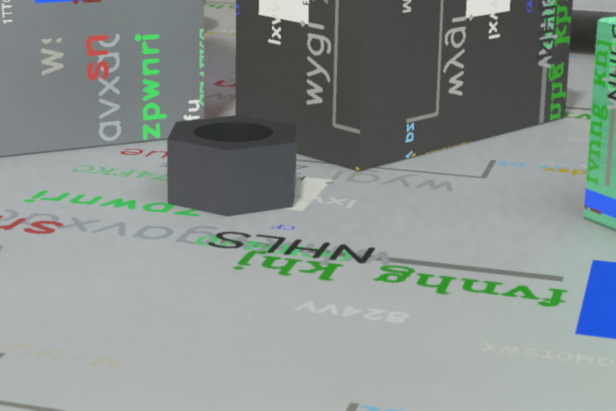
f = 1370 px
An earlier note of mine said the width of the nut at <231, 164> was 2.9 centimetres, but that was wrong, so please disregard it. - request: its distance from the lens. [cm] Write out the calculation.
Physical size ≈ 3.9 cm
Edges: (168, 165), (295, 165)
Size in pixels = 295 − 168 = 127 px
Distance = focal length × physical size ÷ size in pixels = 1370 × 3.9 ÷ 127 = 42.1 cm
